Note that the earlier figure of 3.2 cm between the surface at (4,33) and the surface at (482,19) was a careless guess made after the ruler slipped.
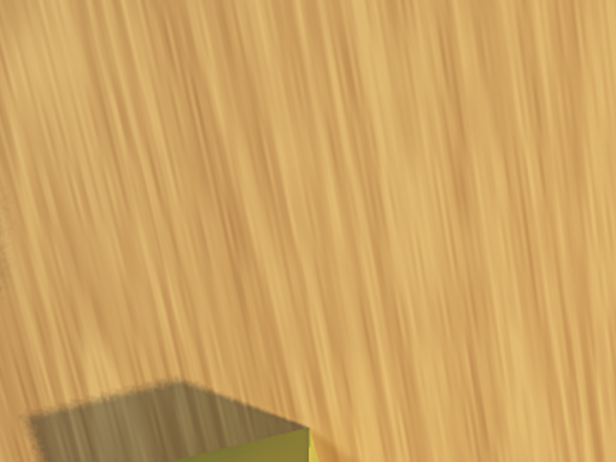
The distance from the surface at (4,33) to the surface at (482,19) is 11.4 cm.
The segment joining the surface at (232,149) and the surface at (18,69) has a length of 5.4 cm.
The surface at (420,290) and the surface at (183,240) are 6.1 cm apart.
